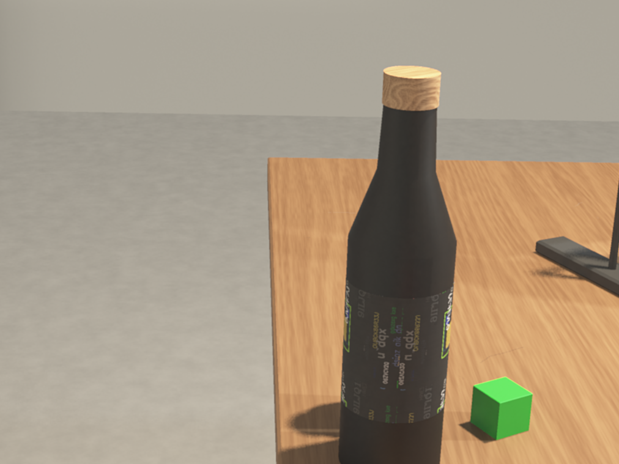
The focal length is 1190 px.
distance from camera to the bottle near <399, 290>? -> about 24.8in
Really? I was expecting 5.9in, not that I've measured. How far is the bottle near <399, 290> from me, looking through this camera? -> about 24.8in
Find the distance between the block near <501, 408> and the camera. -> about 28.1in
